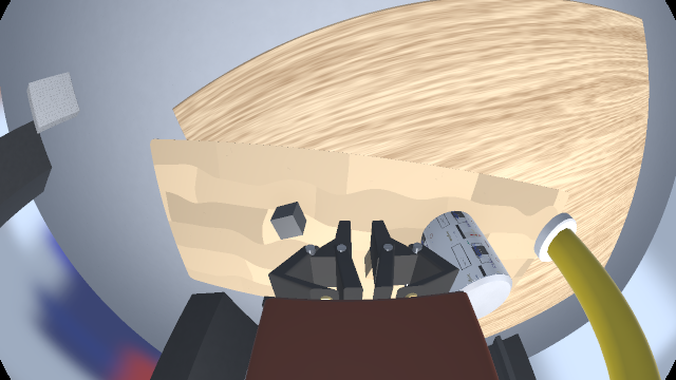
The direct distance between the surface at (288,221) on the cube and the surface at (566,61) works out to 38.3cm.
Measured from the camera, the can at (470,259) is 18.5cm away.
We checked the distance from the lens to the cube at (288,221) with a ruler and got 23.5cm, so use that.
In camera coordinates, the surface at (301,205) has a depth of 25.7cm.
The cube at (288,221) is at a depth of 23.5cm.
